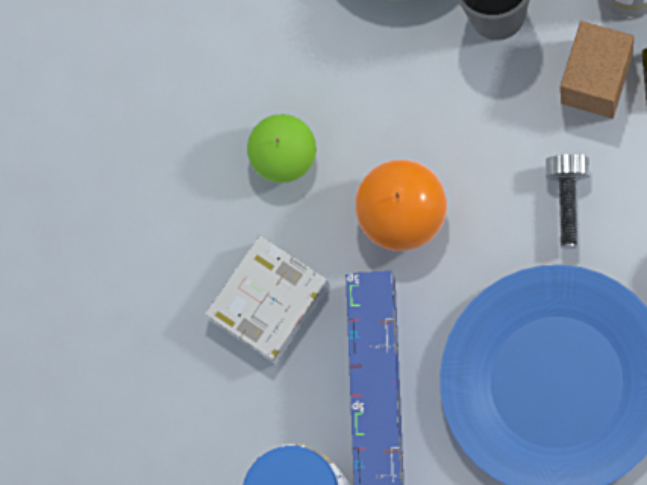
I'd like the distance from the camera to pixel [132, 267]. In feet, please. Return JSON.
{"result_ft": 8.2}
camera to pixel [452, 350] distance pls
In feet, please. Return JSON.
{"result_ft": 8}
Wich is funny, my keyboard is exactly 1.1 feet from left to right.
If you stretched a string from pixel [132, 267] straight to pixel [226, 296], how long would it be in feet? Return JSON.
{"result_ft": 0.3}
